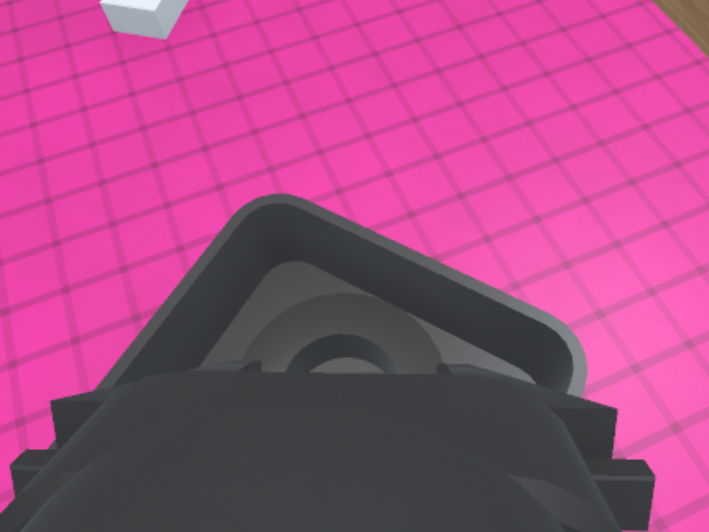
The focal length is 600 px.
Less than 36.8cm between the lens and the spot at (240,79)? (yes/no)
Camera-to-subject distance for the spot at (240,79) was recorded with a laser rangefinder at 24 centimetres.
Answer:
Yes.
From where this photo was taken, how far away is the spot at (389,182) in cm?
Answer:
The camera is 21.3cm from the spot at (389,182).
